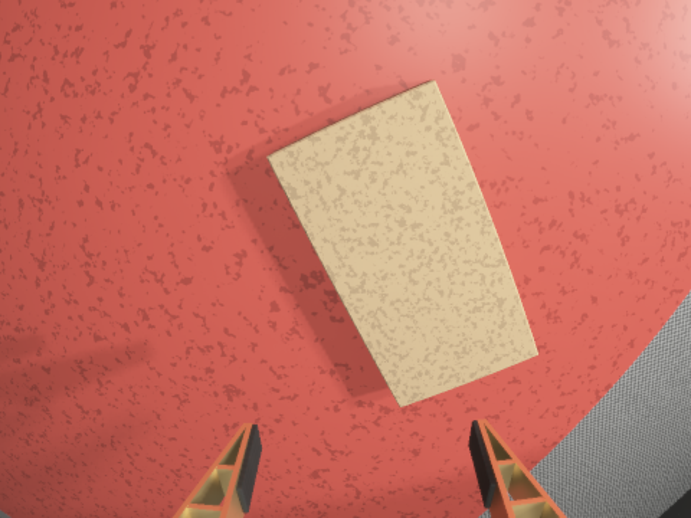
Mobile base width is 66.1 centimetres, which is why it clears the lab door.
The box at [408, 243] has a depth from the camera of 21.4 centimetres.
